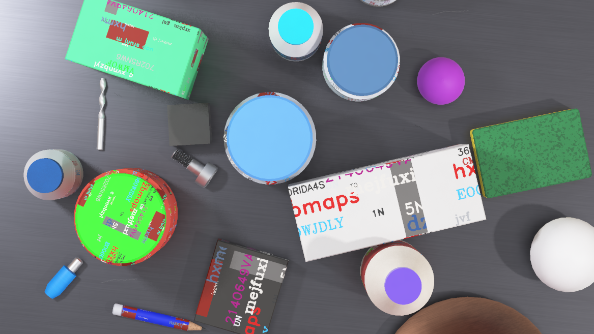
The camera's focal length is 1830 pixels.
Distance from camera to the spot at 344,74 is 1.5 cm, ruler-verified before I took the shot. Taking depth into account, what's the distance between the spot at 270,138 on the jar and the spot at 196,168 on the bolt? around 0.1m
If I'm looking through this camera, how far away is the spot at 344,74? About 1.5m, going by the photo. Is 1.5 cm a typo?
